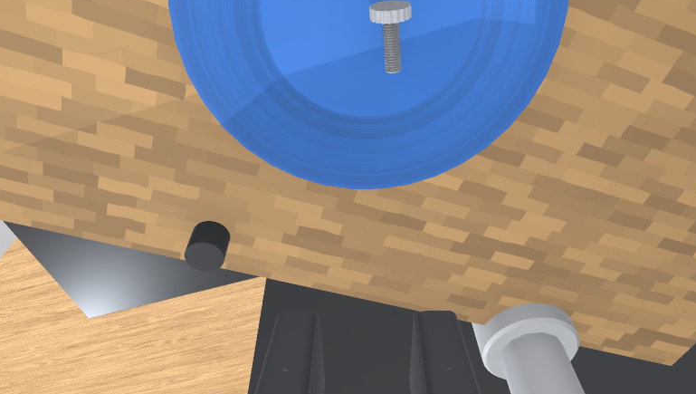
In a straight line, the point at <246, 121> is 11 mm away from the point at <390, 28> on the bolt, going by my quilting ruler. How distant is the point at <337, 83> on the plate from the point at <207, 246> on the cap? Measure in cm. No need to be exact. Just about 15 centimetres.
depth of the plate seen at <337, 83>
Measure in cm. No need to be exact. The camera is 33 centimetres from the plate seen at <337, 83>.
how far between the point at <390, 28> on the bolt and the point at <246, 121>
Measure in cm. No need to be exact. About 11 centimetres, going by the photo. Is 11 mm a typo?
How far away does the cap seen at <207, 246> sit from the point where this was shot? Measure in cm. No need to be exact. Its depth is about 37 centimetres.
